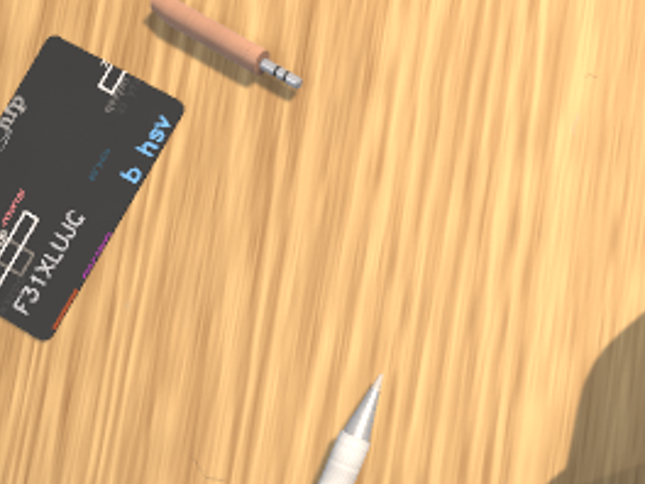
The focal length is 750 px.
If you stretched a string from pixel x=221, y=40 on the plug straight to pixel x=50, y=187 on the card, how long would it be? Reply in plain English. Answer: It's about 70 mm.
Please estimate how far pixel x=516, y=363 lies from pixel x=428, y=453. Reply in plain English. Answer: That's roughly 36 mm.
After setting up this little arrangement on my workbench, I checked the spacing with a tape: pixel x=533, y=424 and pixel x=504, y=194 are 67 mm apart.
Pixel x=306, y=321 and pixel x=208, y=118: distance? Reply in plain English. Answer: 72 mm
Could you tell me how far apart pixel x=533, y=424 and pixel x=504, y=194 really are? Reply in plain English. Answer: From what you told me, 67 mm.
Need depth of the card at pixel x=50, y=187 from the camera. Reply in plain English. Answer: 252 mm from the camera.
